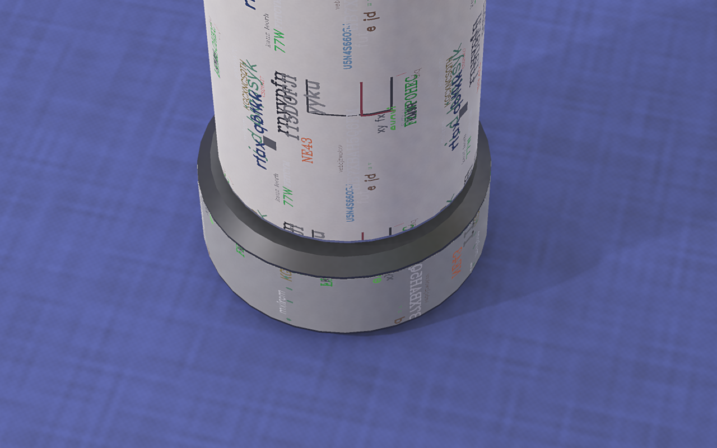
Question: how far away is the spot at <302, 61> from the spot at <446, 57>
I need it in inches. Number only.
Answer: 1.5

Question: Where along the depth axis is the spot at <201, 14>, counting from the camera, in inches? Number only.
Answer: 25.4

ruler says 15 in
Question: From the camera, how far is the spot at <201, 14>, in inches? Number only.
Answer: 15

